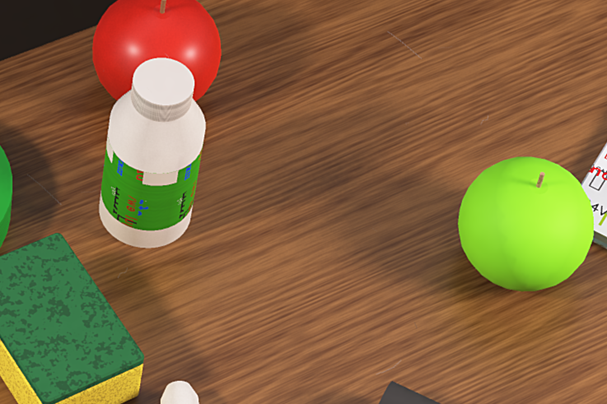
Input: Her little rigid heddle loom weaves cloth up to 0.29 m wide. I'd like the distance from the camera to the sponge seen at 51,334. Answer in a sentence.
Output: In camera coordinates, the sponge seen at 51,334 has a depth of 1.27 m.
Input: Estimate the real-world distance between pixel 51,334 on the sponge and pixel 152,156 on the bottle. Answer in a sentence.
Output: The direct distance between pixel 51,334 on the sponge and pixel 152,156 on the bottle works out to 0.1 m.
